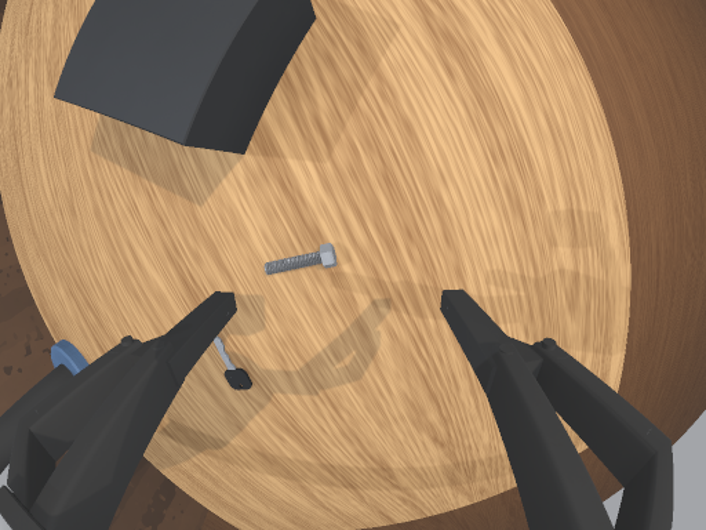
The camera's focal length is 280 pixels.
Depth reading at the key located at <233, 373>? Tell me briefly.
19.6 centimeters from the camera.
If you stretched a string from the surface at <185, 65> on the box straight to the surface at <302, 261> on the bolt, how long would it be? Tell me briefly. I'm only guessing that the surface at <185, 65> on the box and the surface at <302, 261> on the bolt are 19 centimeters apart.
About 11.9 centimeters.
